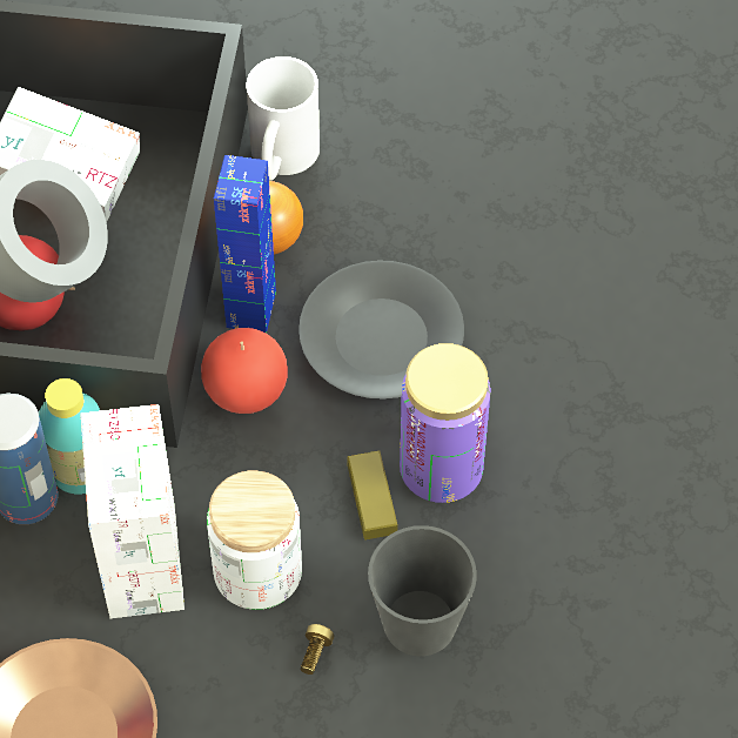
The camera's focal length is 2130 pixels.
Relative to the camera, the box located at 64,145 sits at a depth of 1.88 metres.
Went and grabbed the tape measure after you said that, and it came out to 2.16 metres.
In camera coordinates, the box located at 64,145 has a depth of 2.16 metres.
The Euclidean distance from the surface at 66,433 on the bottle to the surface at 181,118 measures 0.48 metres.
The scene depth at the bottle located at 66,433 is 1.99 metres.
